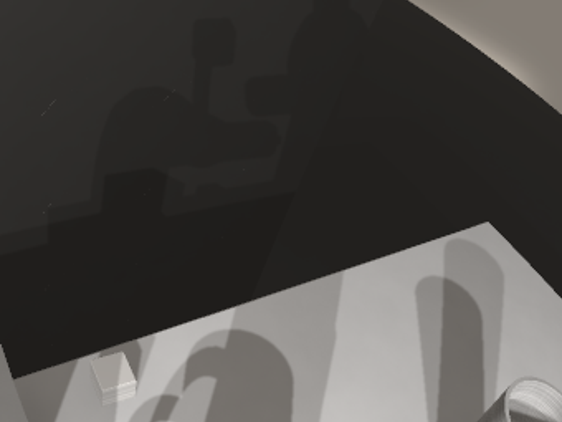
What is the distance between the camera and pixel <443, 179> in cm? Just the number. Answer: 228.9
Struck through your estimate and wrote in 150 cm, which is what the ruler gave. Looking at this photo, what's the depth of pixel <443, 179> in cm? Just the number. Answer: 150
